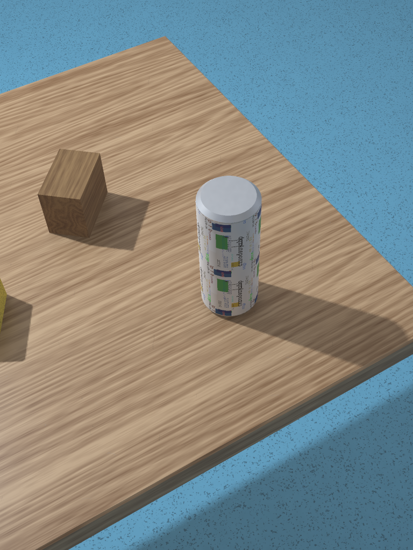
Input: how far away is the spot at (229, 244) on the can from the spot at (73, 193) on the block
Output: Around 194 mm
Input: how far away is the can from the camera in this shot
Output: Around 567 mm
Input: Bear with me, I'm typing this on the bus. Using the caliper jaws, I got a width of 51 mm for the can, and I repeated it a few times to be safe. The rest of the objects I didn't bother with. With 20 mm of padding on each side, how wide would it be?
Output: 91 mm
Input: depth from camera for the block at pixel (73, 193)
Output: Around 682 mm
